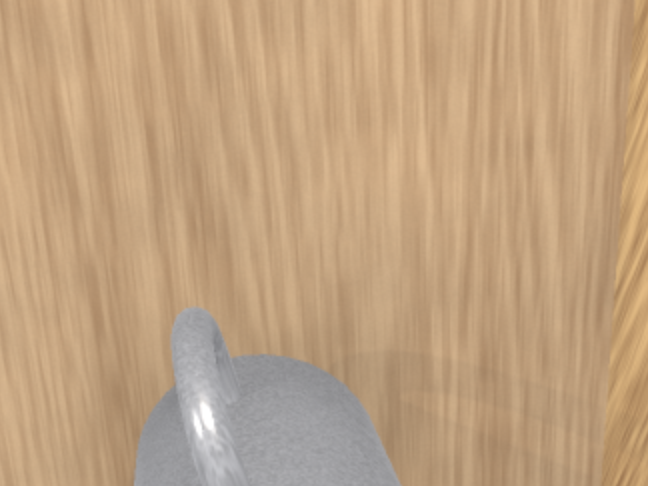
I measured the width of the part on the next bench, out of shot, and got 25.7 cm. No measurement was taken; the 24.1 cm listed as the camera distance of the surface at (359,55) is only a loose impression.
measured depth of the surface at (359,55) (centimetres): 25
